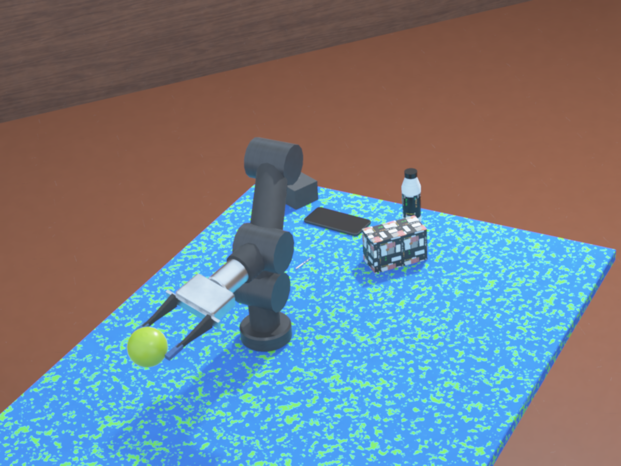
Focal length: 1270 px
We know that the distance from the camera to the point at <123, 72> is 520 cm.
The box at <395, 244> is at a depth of 277 cm.
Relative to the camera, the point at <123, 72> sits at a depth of 520 cm.
